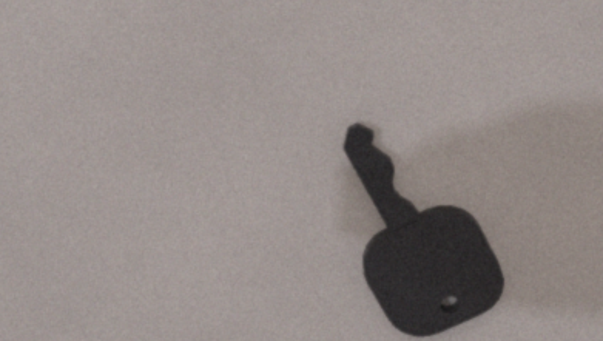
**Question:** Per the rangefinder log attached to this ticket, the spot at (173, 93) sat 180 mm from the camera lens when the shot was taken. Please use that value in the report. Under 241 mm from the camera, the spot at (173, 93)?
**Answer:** yes

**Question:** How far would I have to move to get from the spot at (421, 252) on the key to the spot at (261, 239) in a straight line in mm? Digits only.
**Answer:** 31

